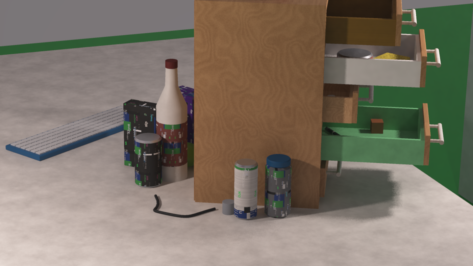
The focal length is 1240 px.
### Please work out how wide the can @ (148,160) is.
about 0.06 m

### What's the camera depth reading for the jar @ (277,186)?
about 2.82 m

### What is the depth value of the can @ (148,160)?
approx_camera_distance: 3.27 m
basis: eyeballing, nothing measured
about 2.99 m

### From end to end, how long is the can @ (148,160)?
about 0.13 m

